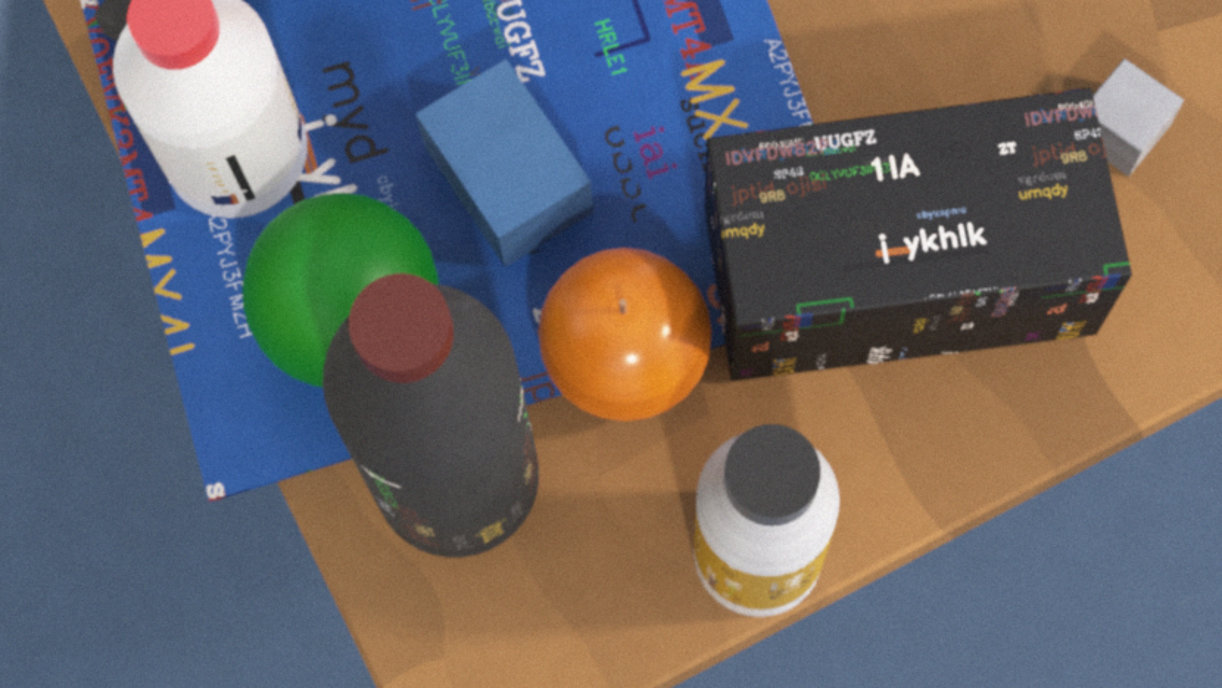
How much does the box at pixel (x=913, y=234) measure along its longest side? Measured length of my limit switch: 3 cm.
The longest visible dimension of the box at pixel (x=913, y=234) is 14 cm.
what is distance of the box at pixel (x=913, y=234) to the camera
The camera sees the box at pixel (x=913, y=234) at a depth of 82 cm.
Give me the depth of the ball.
The depth of the ball is 83 cm.
